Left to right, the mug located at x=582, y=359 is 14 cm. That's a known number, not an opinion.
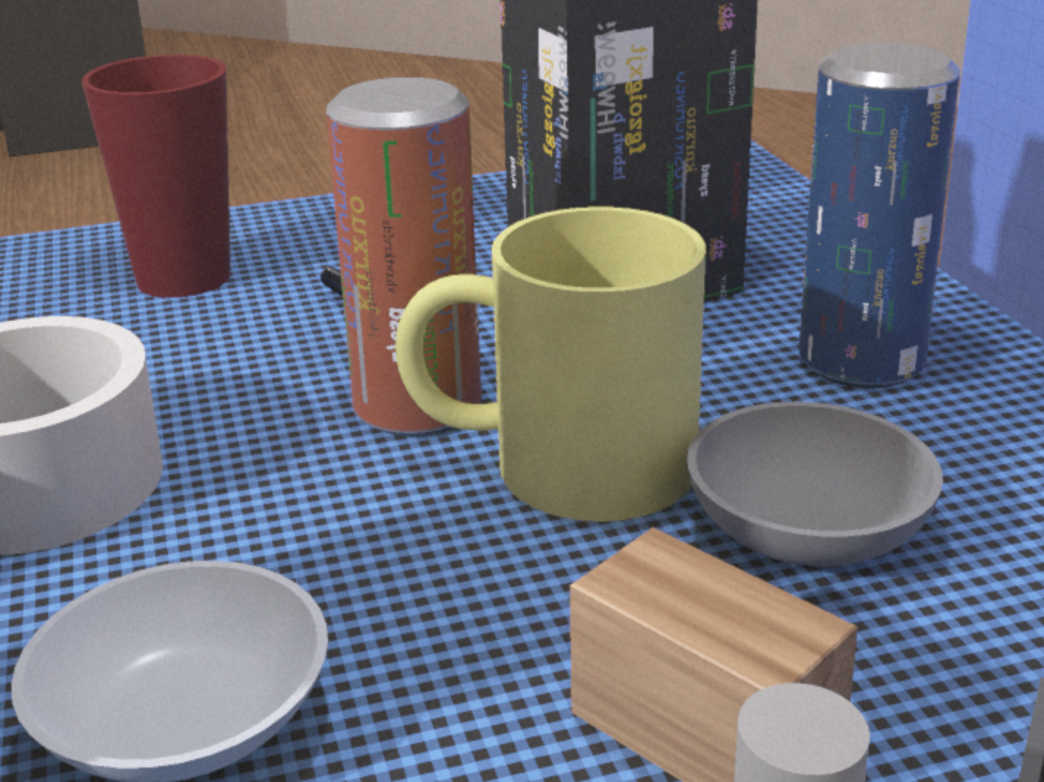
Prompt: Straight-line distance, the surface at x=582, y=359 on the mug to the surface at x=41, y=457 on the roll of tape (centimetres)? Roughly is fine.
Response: A straight line from the surface at x=582, y=359 on the mug to the surface at x=41, y=457 on the roll of tape would be 24 cm long.

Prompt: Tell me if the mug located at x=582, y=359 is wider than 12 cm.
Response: yes

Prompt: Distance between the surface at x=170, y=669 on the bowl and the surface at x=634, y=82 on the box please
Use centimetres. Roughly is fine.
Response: Measured point to point, the surface at x=170, y=669 on the bowl and the surface at x=634, y=82 on the box are 39 cm apart.

